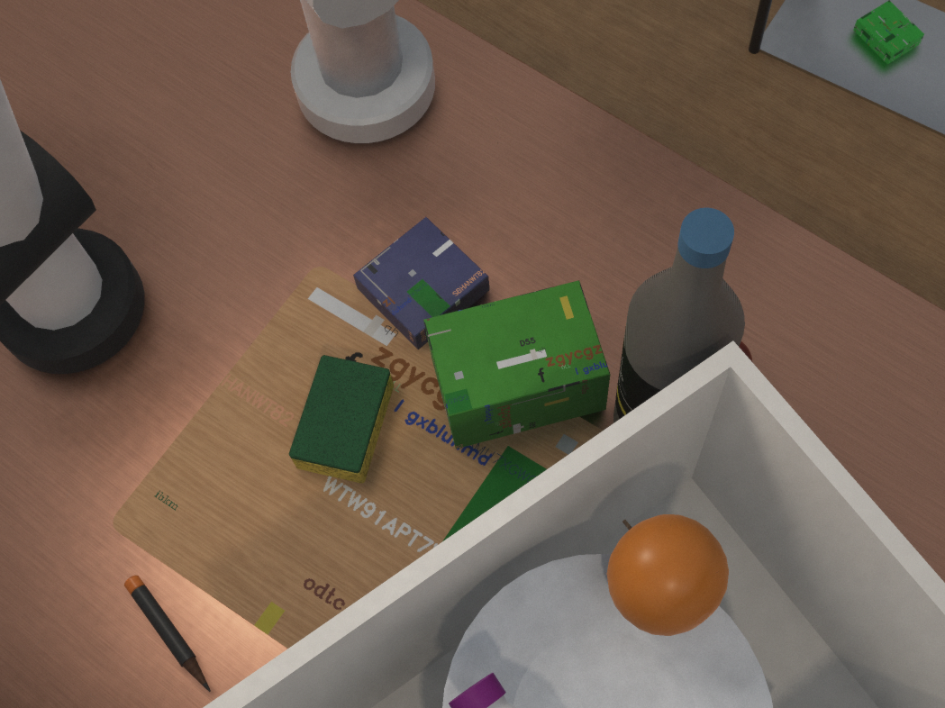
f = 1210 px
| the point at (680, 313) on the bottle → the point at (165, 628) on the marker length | 45 centimeters |
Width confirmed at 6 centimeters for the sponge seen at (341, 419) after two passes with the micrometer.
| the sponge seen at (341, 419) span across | 6 centimeters |
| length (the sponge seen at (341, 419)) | 9 centimeters |
